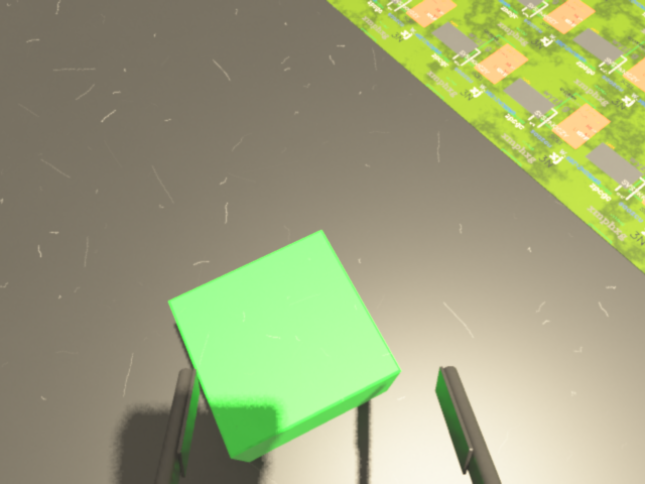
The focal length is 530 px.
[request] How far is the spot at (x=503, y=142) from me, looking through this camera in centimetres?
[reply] 120.3 cm
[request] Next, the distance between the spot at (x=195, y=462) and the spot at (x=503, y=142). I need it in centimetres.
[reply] 111.7 cm
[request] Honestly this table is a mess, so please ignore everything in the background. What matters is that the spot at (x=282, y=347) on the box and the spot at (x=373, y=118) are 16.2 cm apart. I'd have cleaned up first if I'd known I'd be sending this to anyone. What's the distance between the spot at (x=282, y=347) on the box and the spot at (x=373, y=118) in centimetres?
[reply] 16.2 cm
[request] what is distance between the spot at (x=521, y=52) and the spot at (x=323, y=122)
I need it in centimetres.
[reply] 116.8 cm
